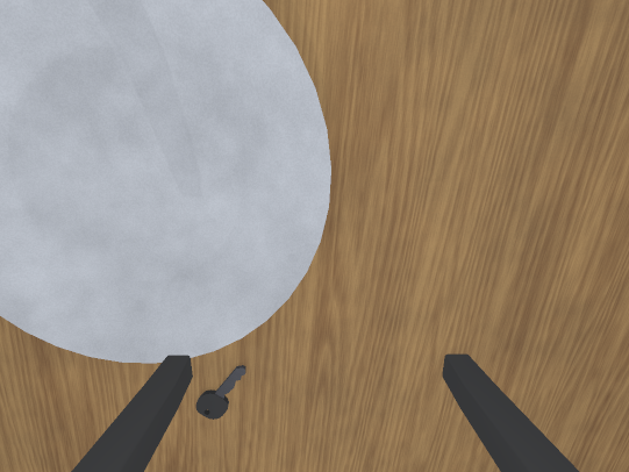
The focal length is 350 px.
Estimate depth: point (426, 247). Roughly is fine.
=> about 0.2m
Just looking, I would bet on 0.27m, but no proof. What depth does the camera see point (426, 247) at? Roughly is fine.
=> about 0.2m
